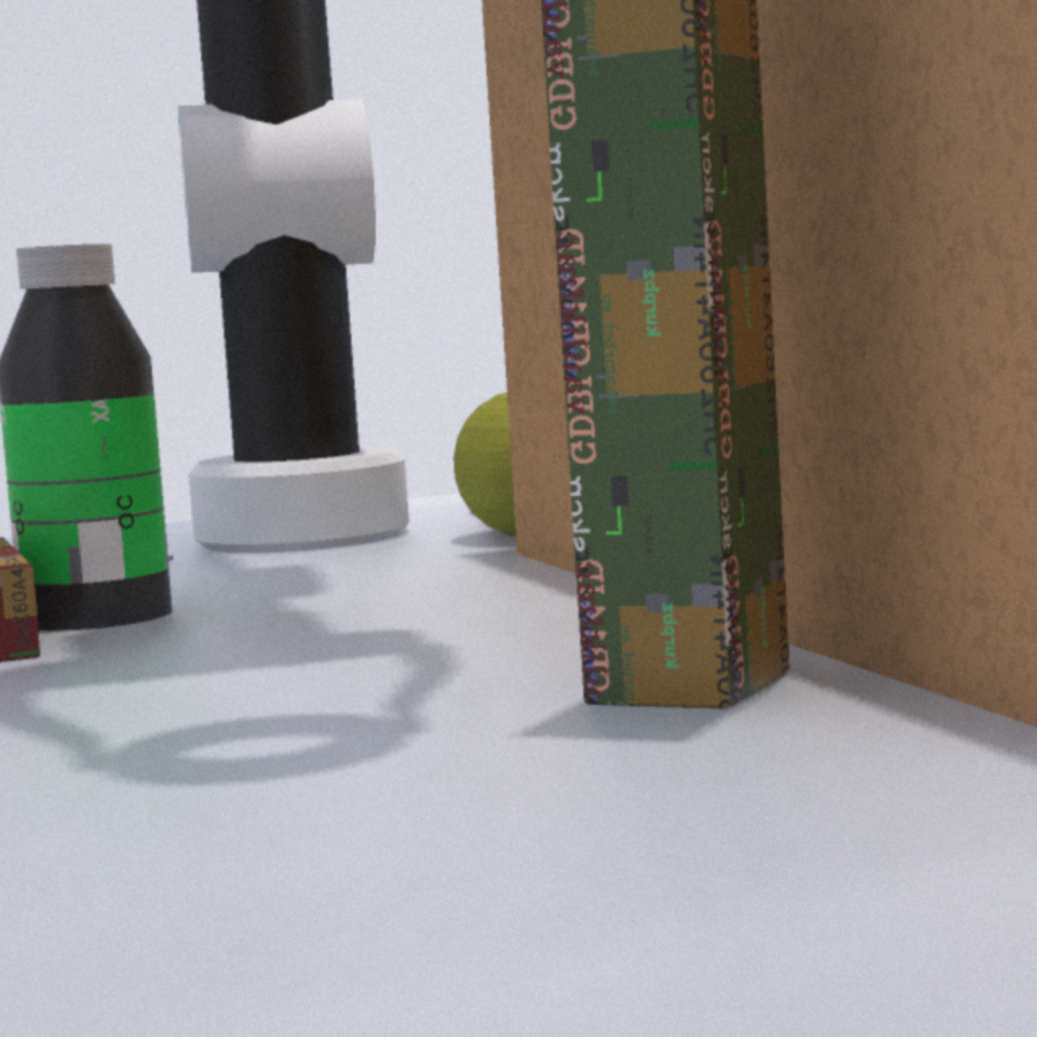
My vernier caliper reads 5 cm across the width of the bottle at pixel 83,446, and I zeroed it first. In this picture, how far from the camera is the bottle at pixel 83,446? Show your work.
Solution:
True span ~ 5.0 cm (from the question)
Edges: (4, 442), (156, 429)
Span in the image = sqrt((156 - 4)**2 + (442 - 429)**2) = 153 px
Focal length ~ 2080 px
Distance from the camera = focal length * true span / span in the image = 2080 * 5.0 / 153 = 68.0 cm
